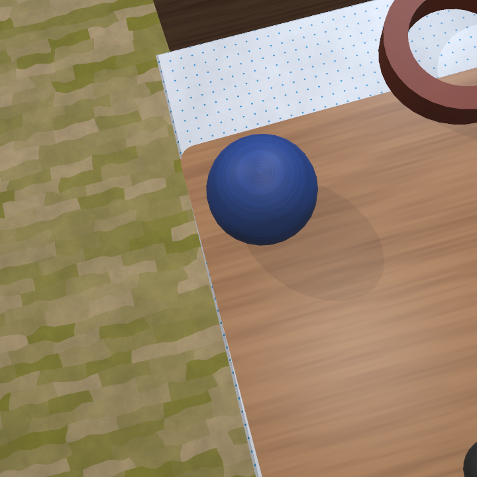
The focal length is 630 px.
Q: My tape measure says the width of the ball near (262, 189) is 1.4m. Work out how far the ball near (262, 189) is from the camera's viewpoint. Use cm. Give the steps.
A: 1.4m can't be right, so I'll go by the picture.
Physical size ≈ 6.7 cm
Endpoints: (209, 207), (314, 172)
Size in the image = √((314 − 209)² + (207 − 172)²) = 111 px
Distance = focal length × physical size / size in the image = 630 × 6.7 / 111 = 38.0 cm
